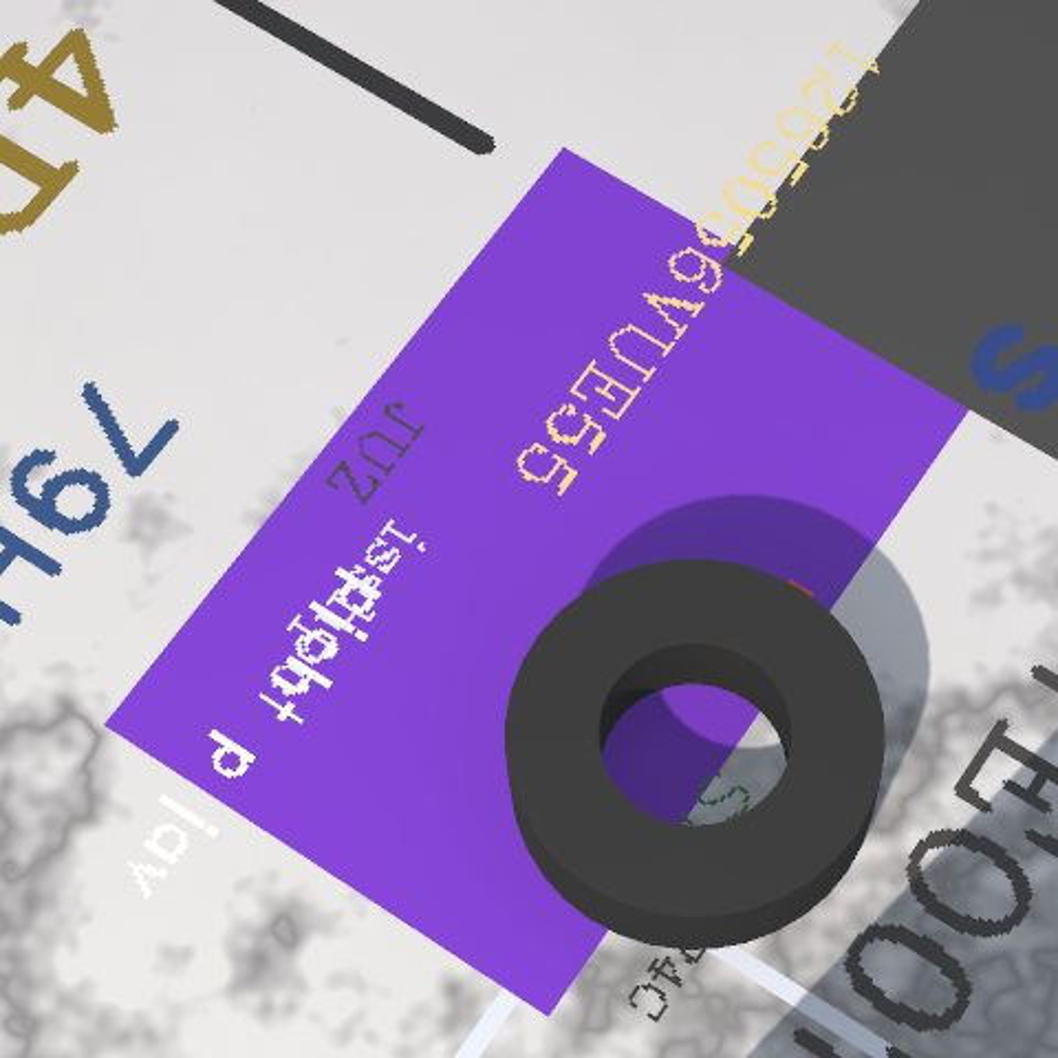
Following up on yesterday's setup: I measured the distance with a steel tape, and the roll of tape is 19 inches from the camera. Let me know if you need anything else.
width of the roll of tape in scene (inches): 2.4
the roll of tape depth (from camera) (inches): 19
